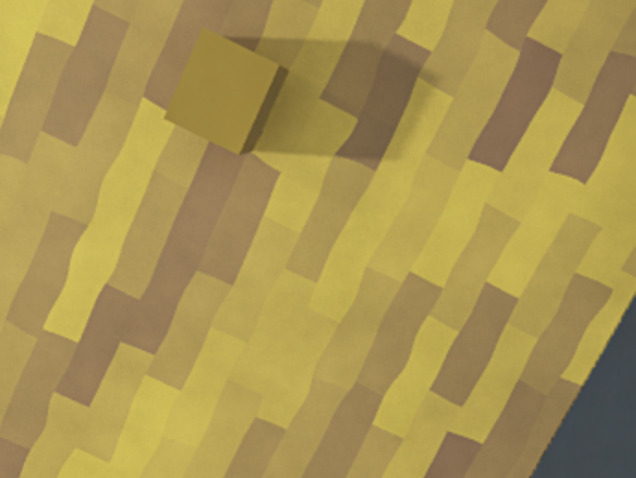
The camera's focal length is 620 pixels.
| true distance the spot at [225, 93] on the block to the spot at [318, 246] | 82 millimetres |
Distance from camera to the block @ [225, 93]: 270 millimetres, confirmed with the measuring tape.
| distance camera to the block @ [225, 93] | 270 millimetres |
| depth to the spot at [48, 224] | 321 millimetres |
